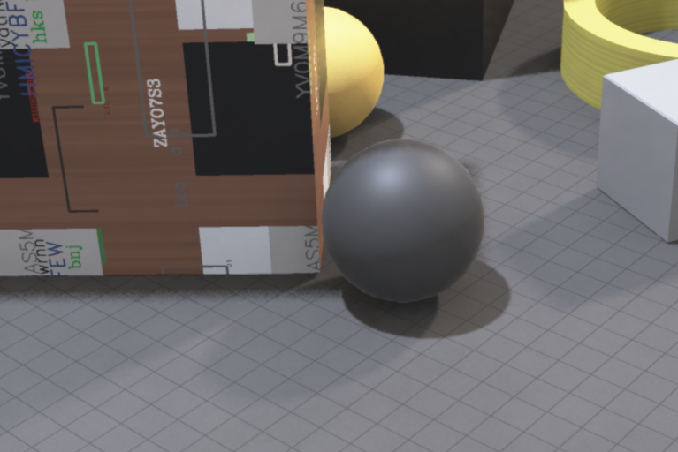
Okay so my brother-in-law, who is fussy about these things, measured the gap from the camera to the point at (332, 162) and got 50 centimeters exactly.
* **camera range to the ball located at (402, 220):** 38.7 centimeters
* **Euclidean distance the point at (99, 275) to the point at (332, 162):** 10.4 centimeters
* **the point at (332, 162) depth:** 50 centimeters
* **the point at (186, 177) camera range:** 41.8 centimeters
